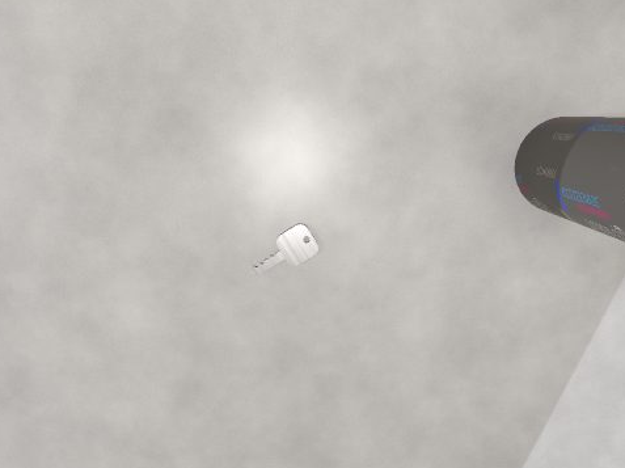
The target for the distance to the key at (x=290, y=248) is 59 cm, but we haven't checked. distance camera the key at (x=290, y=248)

It's 35.7 cm away.

